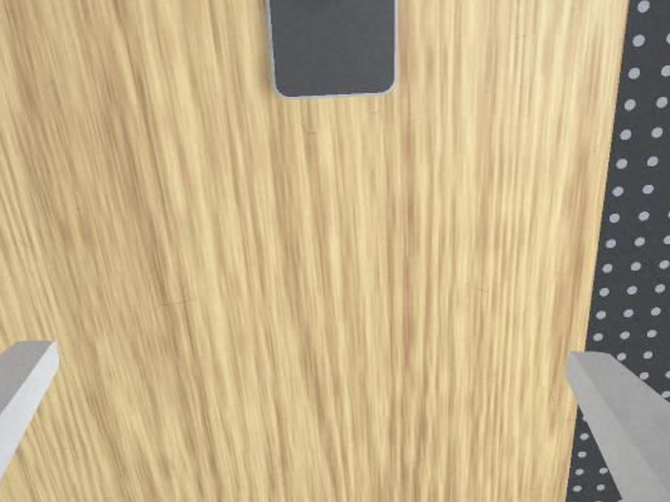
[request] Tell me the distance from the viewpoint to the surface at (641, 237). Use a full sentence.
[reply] The z-distance from the camera to the surface at (641, 237) is 1431 mm.
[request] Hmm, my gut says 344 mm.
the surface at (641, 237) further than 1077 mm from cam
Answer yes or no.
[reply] Yes
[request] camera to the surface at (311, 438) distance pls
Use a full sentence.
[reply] The surface at (311, 438) has a depth from the camera of 513 mm.
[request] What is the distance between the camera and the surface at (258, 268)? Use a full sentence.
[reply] Along the camera's viewing axis, the surface at (258, 268) is 443 mm out.
